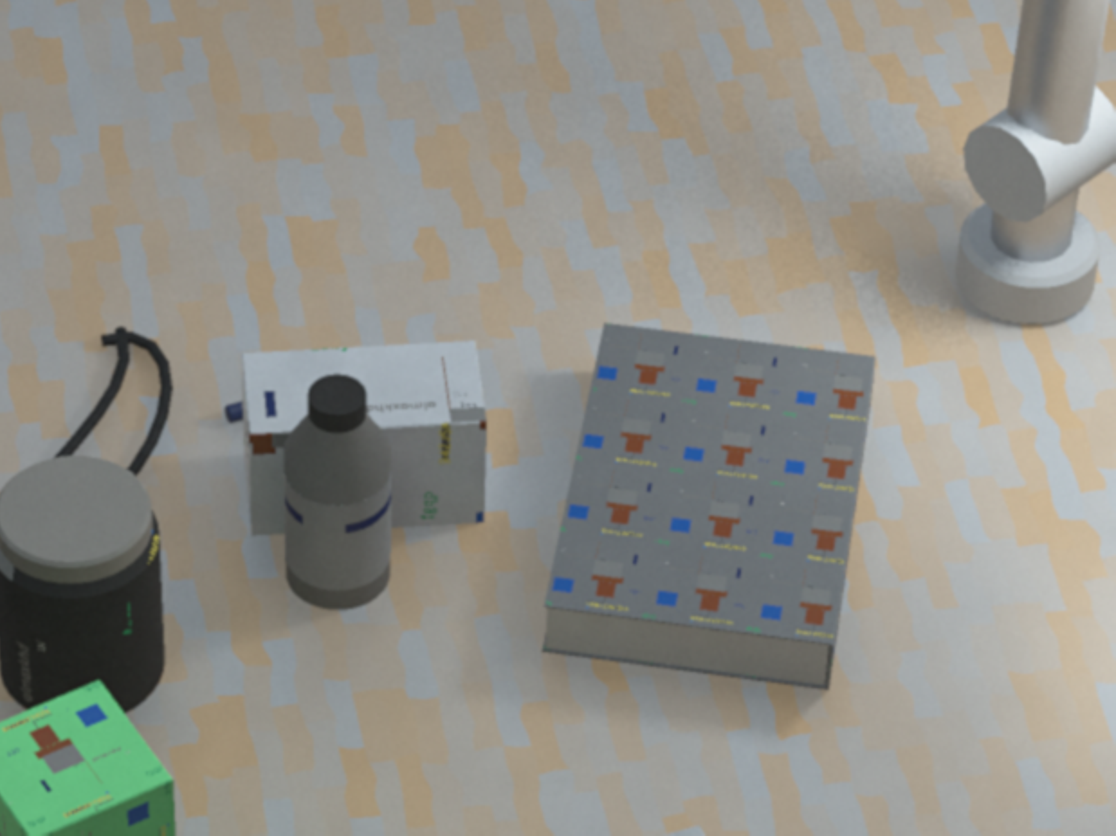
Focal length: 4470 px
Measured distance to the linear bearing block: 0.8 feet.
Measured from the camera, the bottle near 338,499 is 7.5 feet away.
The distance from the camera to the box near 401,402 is 7.7 feet.
